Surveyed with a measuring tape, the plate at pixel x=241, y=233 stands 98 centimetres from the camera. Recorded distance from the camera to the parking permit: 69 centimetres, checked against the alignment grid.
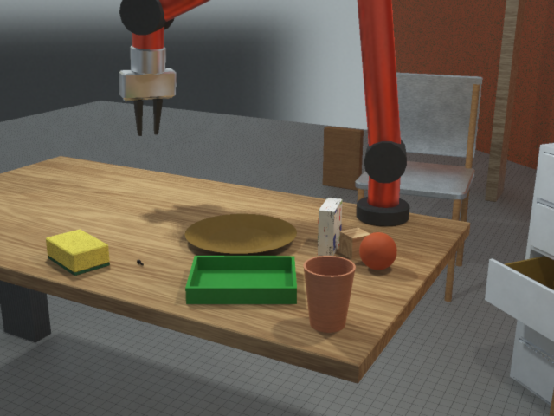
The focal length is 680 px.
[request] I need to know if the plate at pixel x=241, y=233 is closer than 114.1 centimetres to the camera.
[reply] yes
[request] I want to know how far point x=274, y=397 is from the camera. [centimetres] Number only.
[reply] 151
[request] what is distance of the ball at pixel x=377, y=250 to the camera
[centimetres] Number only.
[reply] 84
